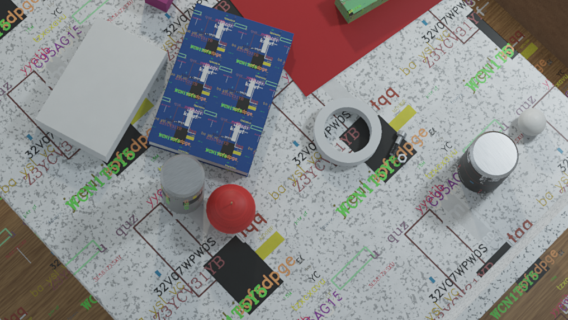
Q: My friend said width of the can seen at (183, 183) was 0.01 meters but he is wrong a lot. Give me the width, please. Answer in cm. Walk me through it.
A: Distance ≈ 193.4 cm
Endpoints: (161, 184), (204, 184)
Span in pixels = 204 − 161 = 43 px
Focal length ≈ 1310 px
Actual span = distance × span in pixels ÷ focal length = 193.4 × 43 ÷ 1310 = 6.3 cm
